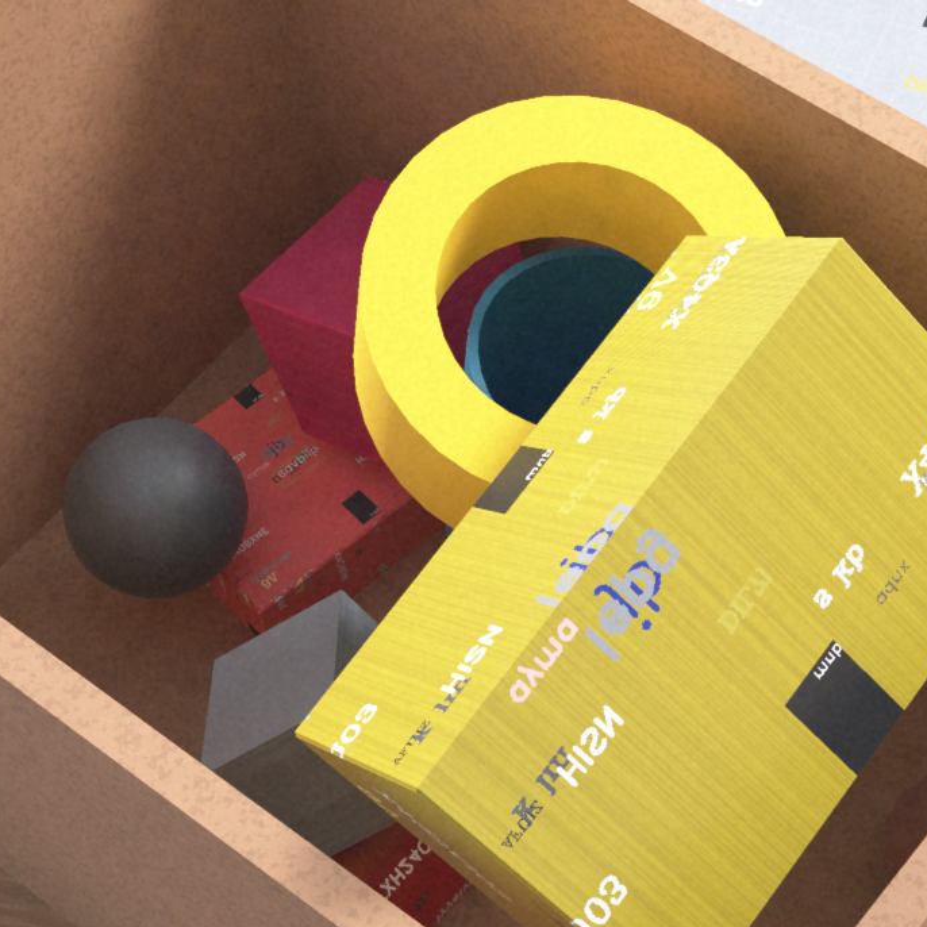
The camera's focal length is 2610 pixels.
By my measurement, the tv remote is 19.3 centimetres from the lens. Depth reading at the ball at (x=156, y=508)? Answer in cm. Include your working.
Real size ≈ 5.6 cm
Edge pixels: (62, 508), (247, 508)
Apparent size = 247 − 62 = 185 px
Depth = focal length × real size / apparent size = 2610 × 5.6 / 185 = 79.0 cm
